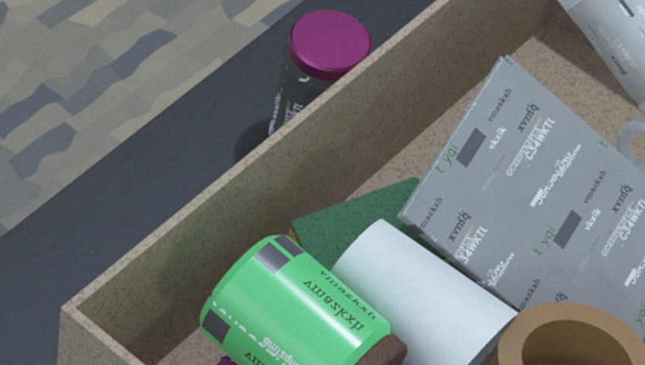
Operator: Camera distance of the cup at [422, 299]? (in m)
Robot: About 1.27 meters
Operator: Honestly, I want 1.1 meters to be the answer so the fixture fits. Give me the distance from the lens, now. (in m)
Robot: About 1.27 meters
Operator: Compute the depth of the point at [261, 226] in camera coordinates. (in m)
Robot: About 1.4 meters
